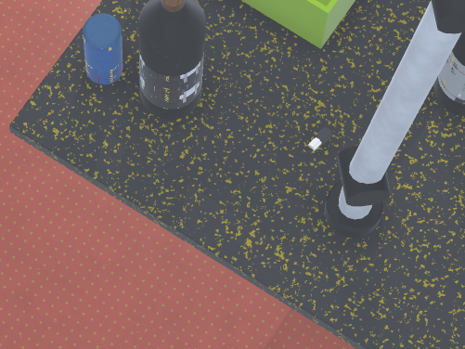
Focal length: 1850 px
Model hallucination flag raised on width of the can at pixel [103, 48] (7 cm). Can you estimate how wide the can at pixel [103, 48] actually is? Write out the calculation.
Distance from the camera ≈ 254.5 cm
Endpoints: (84, 49), (121, 47)
Size in pixels = √((121 − 84)² + (49 − 47)²) = 37 px
Physical size = distance from the camera × size in pixels / focal length = 254.5 × 37 / 1850 = 5.1 cm
